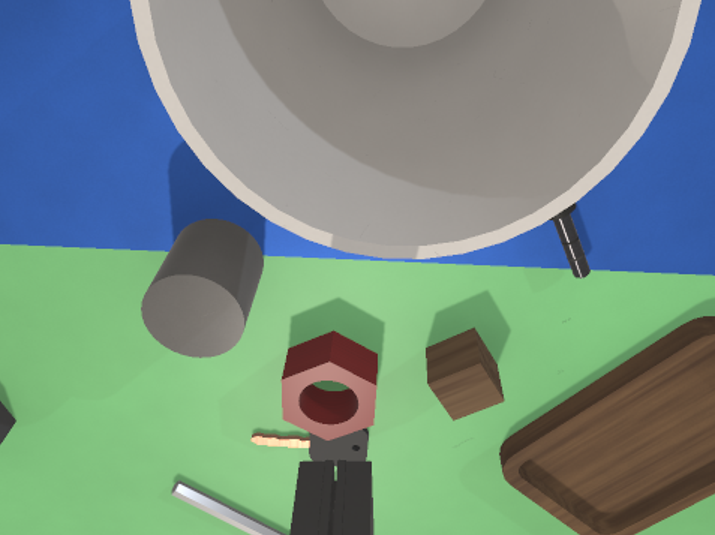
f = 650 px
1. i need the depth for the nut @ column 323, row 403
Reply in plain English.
Roughly 11.1 inches.
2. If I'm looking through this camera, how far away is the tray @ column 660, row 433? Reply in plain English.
Around 11.4 inches.
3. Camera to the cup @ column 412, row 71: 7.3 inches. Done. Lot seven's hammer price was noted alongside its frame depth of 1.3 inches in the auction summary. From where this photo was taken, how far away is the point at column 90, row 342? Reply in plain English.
That's 10.7 inches.
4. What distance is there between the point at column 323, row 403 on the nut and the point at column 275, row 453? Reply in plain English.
Straight line: 1.9 inches.
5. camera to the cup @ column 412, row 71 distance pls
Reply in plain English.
The depth is 7.3 inches.
